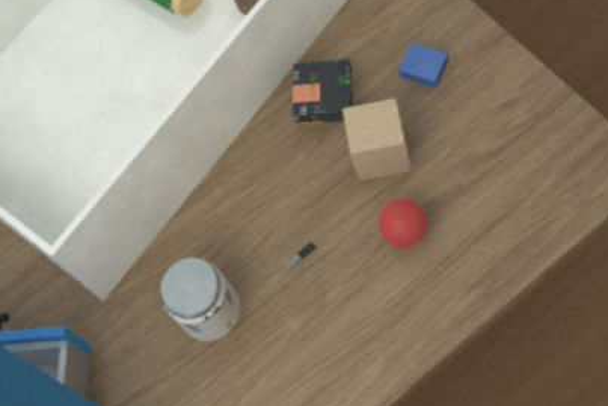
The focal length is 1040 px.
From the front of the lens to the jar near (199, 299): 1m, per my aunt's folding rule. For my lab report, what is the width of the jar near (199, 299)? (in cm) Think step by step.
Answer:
Distance from the camera = 100.0 cm (given)
Edge pixels: (177, 322), (223, 276)
Size in the image = √((223 - 177)² + (322 - 276)²) = 65 px
Physical size = distance from the camera × size in the image / focal length = 100.0 × 65 / 1040 = 6.2 cm
